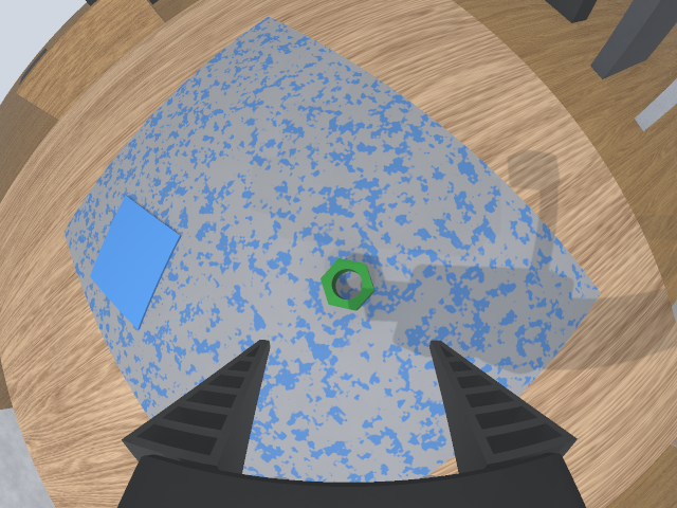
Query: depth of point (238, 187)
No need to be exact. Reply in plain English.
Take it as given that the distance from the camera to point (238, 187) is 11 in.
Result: The camera sees point (238, 187) at a depth of 11 in.
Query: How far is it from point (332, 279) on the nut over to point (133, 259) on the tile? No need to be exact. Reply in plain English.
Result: A straight line from point (332, 279) on the nut to point (133, 259) on the tile would be 9 in long.
